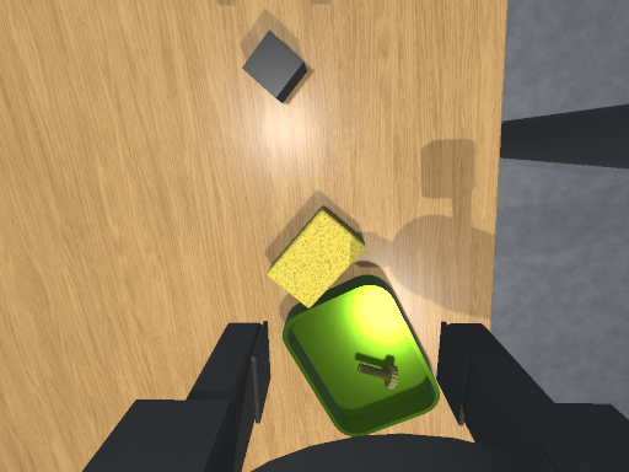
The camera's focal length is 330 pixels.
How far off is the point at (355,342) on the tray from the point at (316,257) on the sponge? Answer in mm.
138
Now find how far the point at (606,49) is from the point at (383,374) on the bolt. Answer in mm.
1416
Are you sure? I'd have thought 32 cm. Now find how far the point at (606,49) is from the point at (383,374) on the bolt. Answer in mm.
1416
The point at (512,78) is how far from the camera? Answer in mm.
1185
